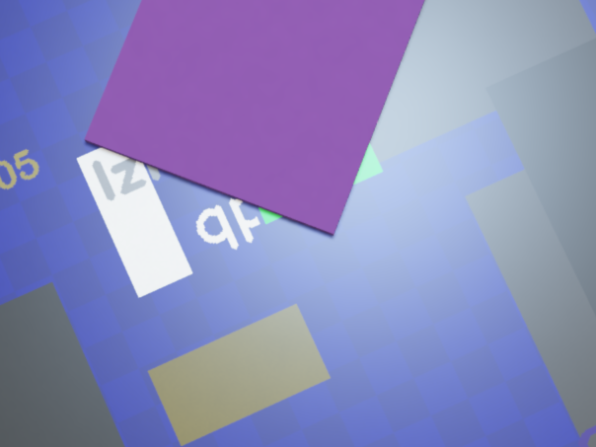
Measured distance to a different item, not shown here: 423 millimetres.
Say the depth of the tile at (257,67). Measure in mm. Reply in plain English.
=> 448 millimetres, roughly.
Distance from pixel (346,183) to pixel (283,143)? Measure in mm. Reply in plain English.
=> Roughly 18 millimetres.
